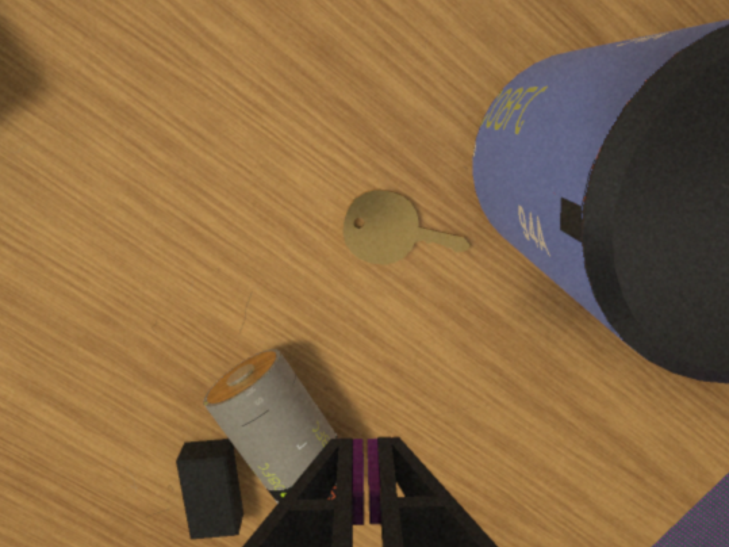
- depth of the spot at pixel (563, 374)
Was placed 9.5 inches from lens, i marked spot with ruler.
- 9.5 inches
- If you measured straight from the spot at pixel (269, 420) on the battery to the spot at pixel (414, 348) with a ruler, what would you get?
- 2.5 inches
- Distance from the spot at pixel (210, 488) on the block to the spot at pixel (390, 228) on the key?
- 4.9 inches
